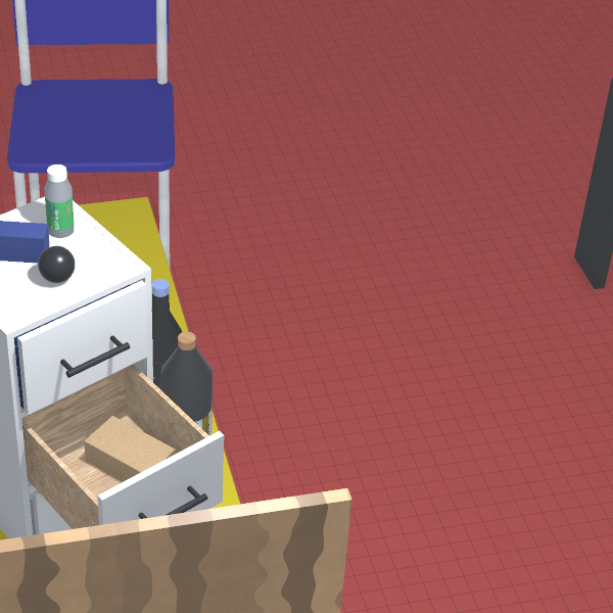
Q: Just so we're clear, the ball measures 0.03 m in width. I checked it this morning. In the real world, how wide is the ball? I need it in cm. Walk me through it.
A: Real span ≈ 3.0 cm (given)
So the width is 3.0 cm.
